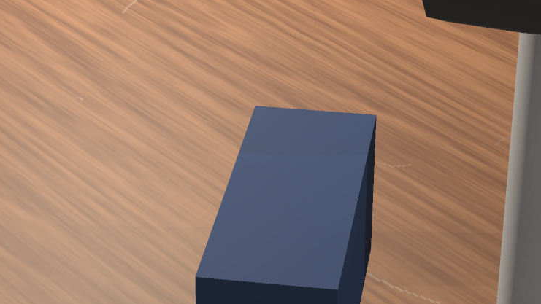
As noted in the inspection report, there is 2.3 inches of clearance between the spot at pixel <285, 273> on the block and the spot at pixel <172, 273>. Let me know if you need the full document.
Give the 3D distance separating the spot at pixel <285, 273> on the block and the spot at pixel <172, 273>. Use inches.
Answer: 2.3 inches
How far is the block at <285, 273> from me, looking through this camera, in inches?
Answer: Approx. 11.2 inches
